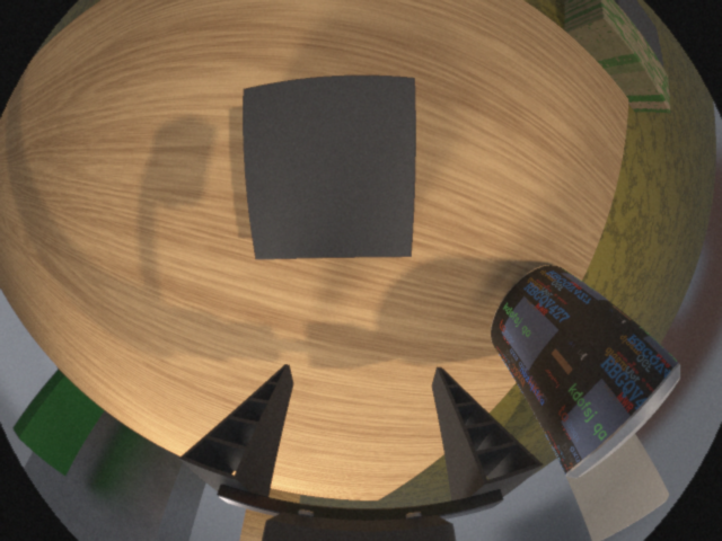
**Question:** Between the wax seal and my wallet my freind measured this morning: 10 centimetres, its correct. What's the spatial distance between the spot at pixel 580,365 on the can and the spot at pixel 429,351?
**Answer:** 9.6 centimetres

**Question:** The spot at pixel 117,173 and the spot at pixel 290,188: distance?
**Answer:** 14.1 centimetres

